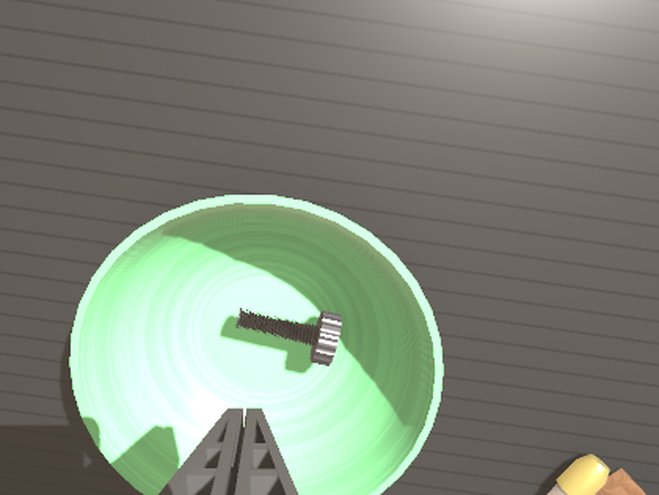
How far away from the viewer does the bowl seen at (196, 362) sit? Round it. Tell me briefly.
The bowl seen at (196, 362) is at a depth of 9 in.
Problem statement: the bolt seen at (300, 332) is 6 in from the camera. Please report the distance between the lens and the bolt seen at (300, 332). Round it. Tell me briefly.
Seen from the camera, the bolt seen at (300, 332) lies at a depth of 6 in.
